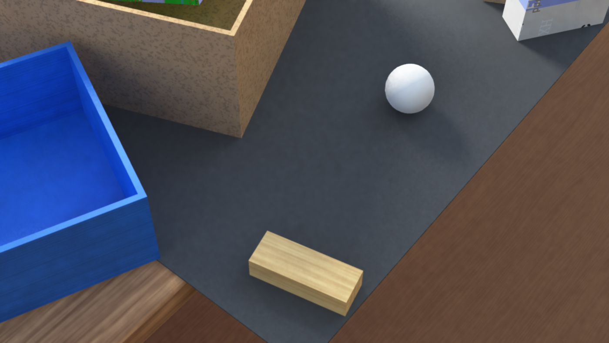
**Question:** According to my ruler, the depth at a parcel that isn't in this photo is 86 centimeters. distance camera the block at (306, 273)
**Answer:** 66.8 centimeters.

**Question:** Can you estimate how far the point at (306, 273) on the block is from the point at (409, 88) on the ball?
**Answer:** 19.4 centimeters.

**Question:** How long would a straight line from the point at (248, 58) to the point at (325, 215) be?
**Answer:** 14.2 centimeters.

